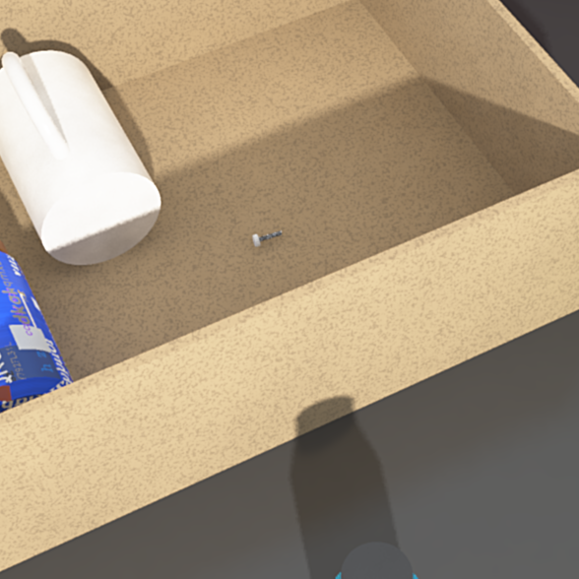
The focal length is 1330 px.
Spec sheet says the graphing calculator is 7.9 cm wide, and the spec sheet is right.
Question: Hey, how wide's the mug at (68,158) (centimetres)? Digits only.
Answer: 6.9

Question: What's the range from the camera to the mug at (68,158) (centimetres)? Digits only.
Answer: 74.2

